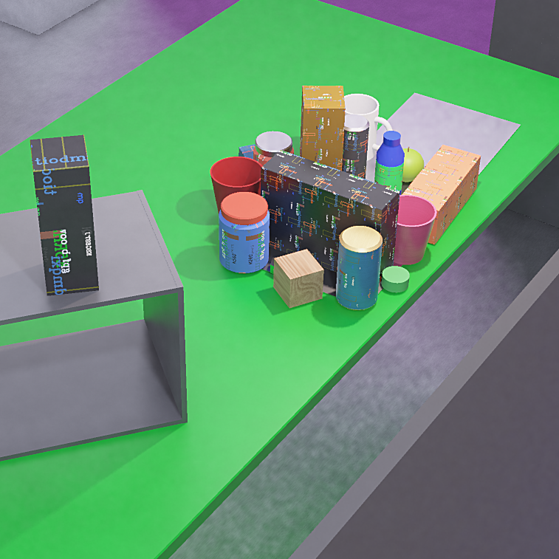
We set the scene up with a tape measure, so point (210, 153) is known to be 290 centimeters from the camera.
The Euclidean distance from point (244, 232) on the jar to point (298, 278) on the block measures 14 centimeters.
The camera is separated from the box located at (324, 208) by 251 centimeters.
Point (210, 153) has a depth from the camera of 290 centimeters.
